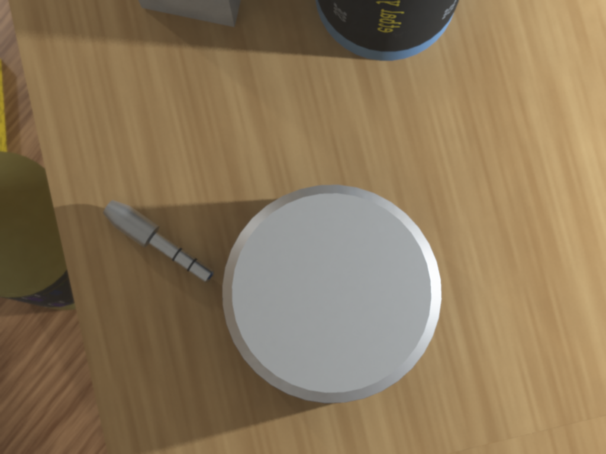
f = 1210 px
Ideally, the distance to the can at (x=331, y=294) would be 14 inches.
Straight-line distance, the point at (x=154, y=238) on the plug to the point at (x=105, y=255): 0.9 inches.
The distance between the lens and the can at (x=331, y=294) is 18.3 inches.
